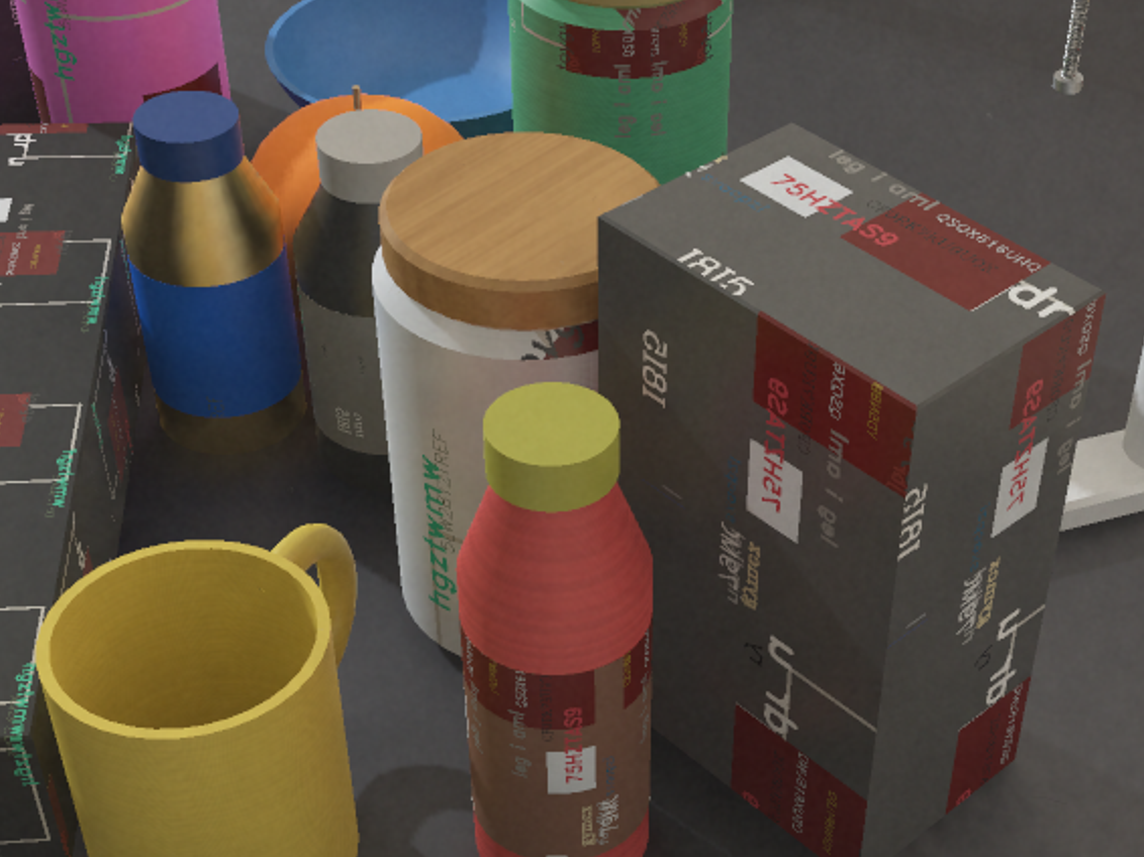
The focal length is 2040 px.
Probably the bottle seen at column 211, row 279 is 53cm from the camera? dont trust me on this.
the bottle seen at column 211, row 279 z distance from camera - 60.7cm
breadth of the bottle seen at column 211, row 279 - 4.5cm
